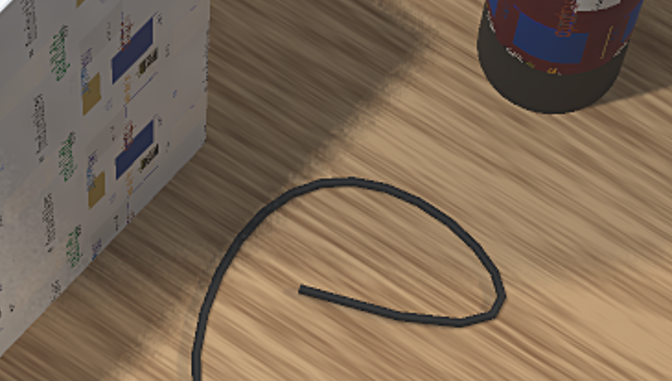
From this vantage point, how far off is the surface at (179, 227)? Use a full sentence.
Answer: The camera depth at the surface at (179, 227) is 124.6 centimetres.
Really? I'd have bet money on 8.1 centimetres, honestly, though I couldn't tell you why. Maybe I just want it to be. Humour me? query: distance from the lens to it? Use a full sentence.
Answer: The surface at (179, 227) is at a depth of 124.6 centimetres.
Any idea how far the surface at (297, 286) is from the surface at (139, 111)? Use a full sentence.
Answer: A straight line from the surface at (297, 286) to the surface at (139, 111) would be 12.2 centimetres long.
